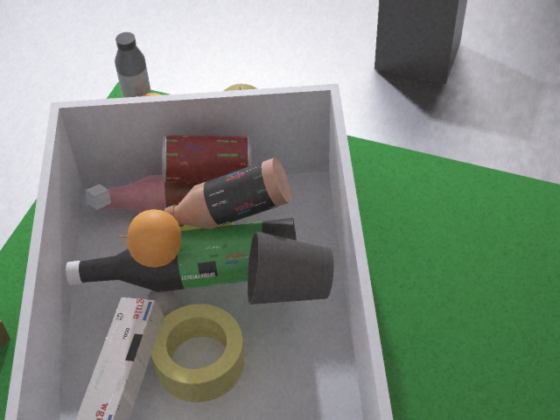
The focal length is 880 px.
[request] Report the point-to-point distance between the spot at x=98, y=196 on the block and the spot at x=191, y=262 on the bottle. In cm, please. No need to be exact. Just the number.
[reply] 21
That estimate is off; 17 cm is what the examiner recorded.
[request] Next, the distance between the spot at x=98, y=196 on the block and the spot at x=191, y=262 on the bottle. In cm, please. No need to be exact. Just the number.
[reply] 17
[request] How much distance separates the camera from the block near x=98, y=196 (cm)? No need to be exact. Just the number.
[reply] 102
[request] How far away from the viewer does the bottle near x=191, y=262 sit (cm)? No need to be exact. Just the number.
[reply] 92
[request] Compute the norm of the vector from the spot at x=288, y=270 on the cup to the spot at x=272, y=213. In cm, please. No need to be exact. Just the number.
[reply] 22
